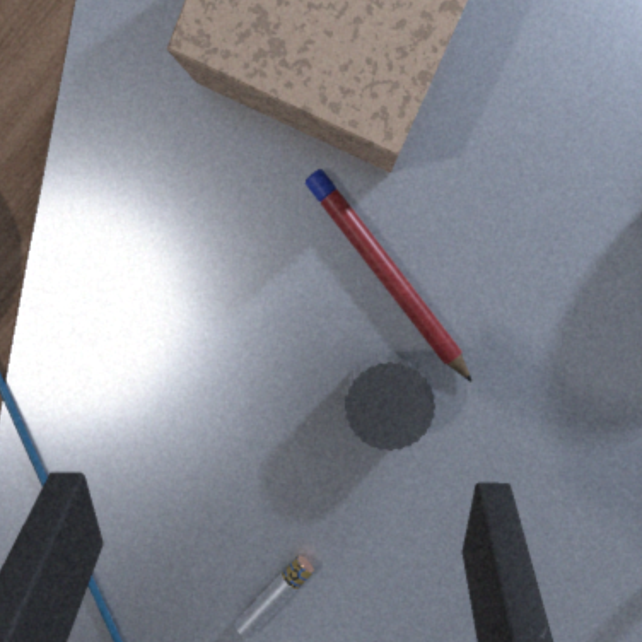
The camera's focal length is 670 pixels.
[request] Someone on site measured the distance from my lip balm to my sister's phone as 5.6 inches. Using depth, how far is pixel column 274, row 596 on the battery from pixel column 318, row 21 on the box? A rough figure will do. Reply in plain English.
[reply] Approximately 9 inches.
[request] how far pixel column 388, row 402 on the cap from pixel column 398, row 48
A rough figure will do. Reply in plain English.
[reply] About 5 inches.
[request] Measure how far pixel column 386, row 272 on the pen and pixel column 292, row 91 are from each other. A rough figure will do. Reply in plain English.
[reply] Roughly 3 inches in a straight line.
